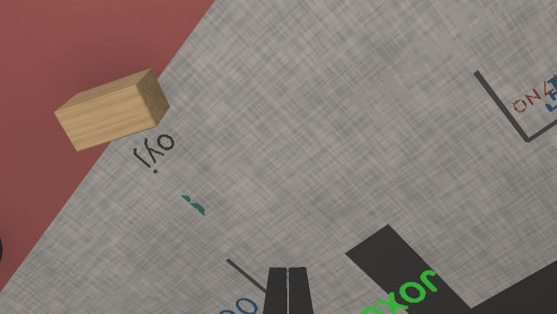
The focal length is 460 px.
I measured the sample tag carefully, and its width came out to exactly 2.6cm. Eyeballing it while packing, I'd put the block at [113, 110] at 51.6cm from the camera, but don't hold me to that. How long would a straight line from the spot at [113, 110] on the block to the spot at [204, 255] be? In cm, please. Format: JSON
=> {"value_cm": 14.8}
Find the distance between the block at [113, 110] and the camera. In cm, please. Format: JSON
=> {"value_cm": 27.7}
